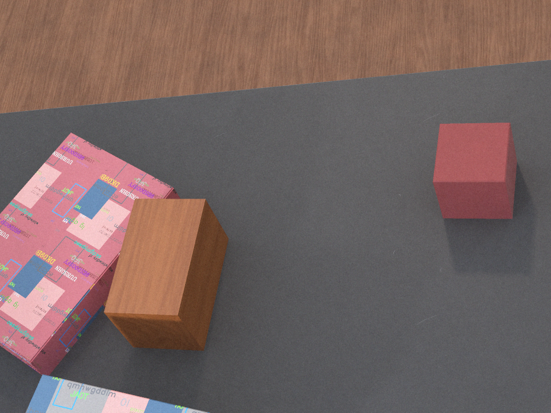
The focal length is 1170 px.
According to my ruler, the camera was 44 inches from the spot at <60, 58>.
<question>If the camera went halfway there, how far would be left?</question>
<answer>That comes to 22 inches.</answer>
